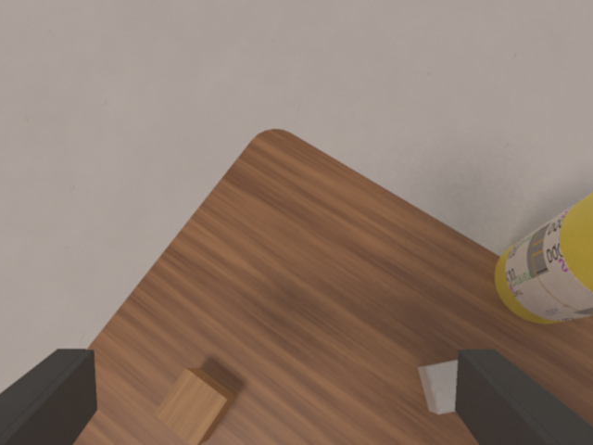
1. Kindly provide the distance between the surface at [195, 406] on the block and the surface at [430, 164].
approx. 0.178 m
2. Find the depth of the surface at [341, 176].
approx. 0.262 m
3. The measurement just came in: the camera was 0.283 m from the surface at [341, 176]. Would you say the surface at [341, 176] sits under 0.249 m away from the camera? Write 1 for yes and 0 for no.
0
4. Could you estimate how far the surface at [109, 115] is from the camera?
approx. 0.307 m
